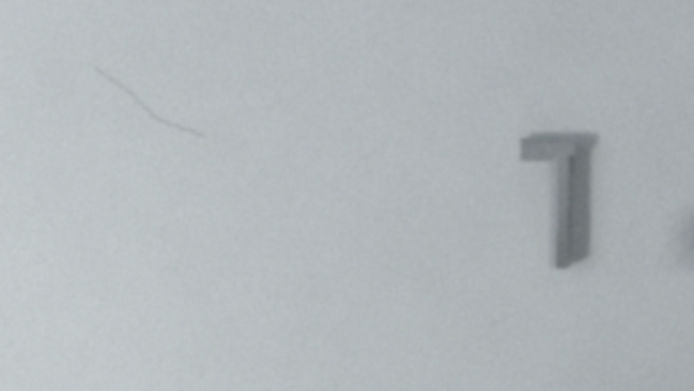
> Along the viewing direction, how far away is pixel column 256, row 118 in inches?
9.6 in.
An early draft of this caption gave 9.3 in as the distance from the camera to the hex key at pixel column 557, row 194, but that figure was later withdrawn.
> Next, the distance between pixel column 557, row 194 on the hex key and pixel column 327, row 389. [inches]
3.5 in.
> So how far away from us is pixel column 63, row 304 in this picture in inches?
10 in.
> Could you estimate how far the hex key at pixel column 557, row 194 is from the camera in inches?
9.1 in.
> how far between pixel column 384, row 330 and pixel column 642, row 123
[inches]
3.8 in.
